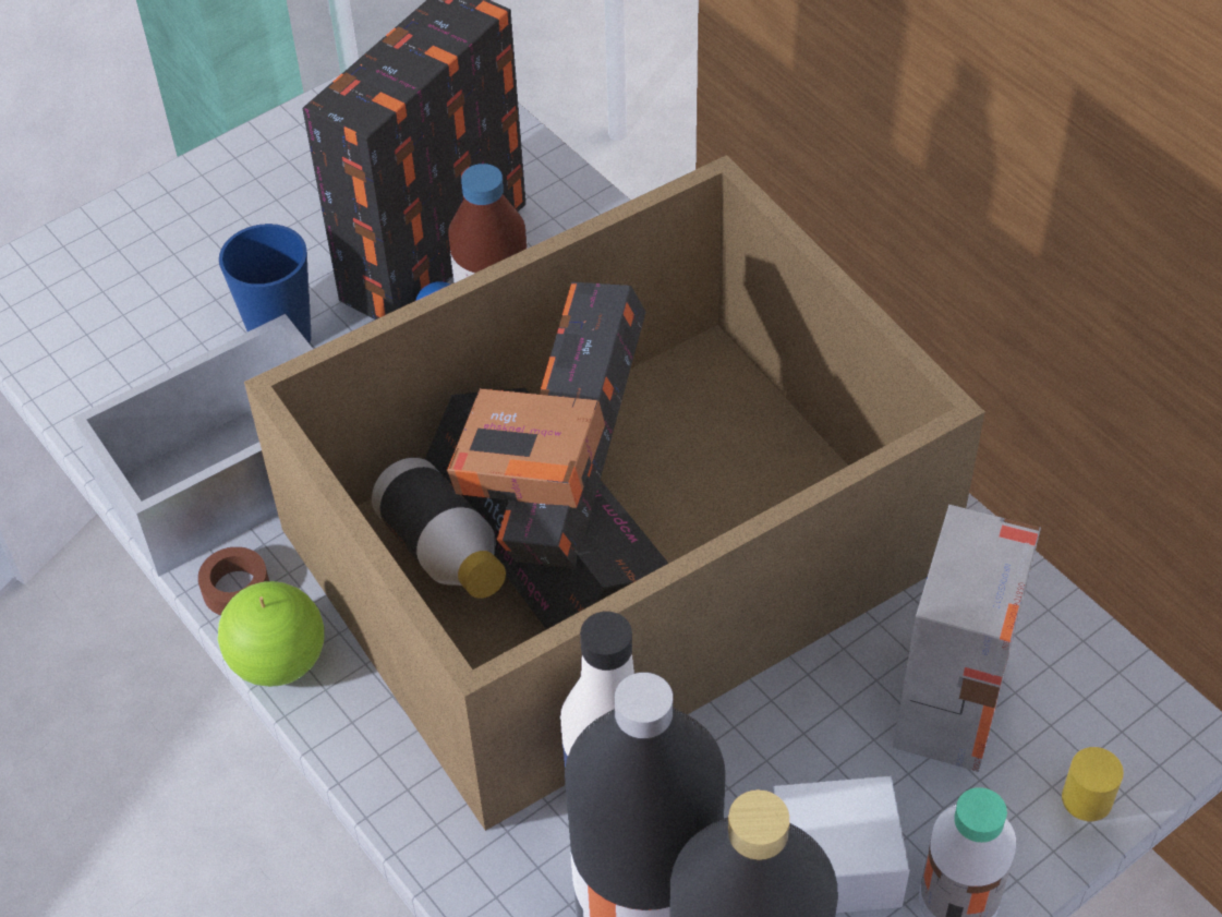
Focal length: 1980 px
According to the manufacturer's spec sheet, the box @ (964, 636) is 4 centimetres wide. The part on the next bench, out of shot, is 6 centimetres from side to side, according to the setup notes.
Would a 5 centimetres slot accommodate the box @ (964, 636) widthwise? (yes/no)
Yes
